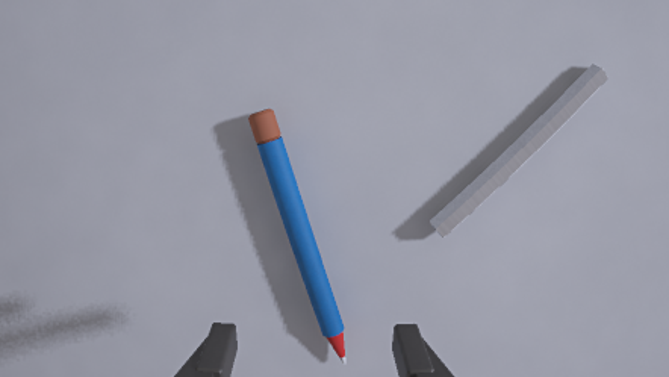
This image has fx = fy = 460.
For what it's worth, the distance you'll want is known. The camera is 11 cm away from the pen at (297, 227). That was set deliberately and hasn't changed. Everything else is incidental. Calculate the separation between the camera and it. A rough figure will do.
11 cm
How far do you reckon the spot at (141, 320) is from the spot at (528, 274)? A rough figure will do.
11 cm
